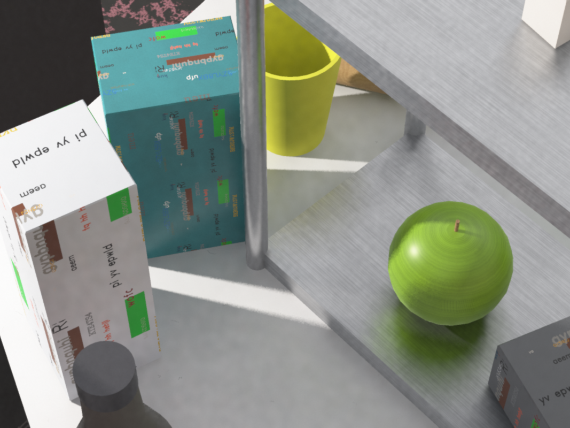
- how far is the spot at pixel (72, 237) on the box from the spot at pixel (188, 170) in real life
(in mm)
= 144
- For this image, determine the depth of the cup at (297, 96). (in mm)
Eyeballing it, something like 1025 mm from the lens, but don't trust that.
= 953
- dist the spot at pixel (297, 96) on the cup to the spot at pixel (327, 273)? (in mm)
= 125
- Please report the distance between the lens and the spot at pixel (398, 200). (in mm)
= 977
